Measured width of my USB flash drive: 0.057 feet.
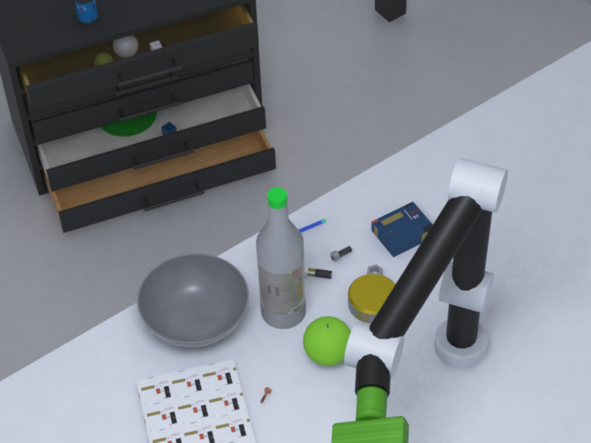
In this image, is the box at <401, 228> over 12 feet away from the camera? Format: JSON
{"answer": false}
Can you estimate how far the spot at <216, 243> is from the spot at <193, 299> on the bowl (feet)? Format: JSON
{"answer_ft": 3}
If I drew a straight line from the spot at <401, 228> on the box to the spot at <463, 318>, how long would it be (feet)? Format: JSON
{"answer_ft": 1}
